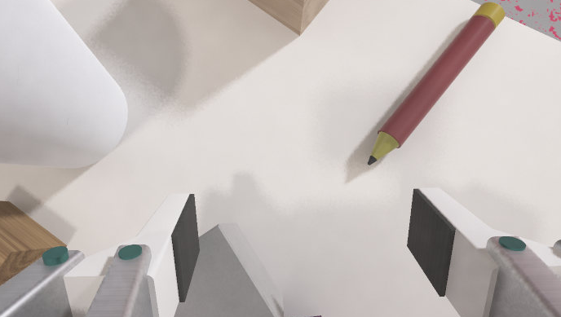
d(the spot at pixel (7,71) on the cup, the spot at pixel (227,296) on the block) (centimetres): 8
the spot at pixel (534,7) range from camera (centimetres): 18
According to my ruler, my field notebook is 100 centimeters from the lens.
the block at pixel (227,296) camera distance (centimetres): 11
